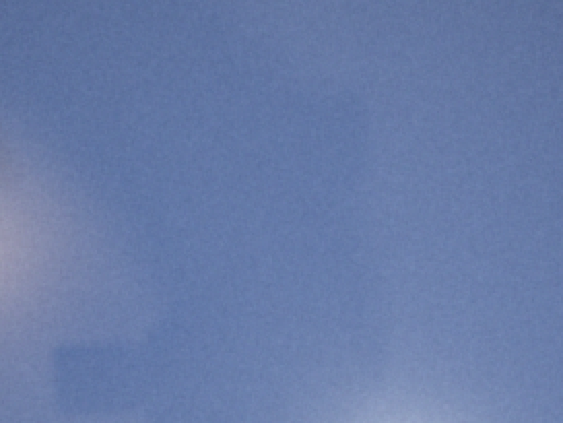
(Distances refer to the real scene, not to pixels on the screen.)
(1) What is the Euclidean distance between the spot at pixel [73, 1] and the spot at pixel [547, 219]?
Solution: Approx. 26.7 centimeters.
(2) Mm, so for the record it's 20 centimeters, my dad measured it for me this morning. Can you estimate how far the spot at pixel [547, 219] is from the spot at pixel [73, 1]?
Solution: 20 centimeters.
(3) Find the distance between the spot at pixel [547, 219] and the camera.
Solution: Approx. 21.7 centimeters.
